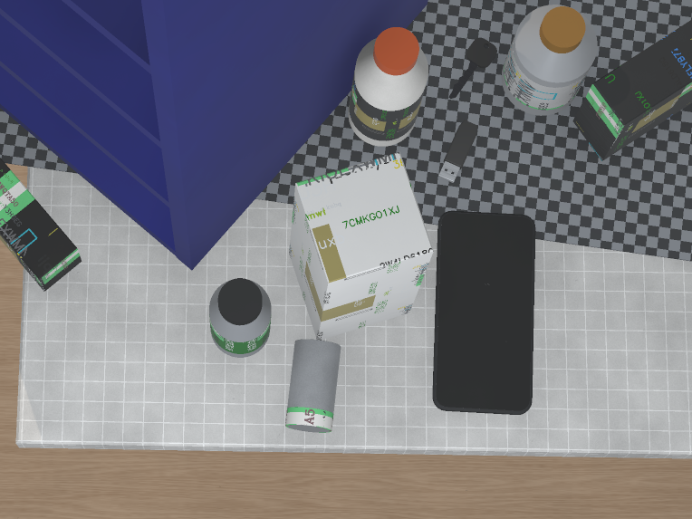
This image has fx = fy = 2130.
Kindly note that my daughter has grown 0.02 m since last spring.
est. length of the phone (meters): 0.14
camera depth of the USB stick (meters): 1.55
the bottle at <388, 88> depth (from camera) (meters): 1.45
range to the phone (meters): 1.52
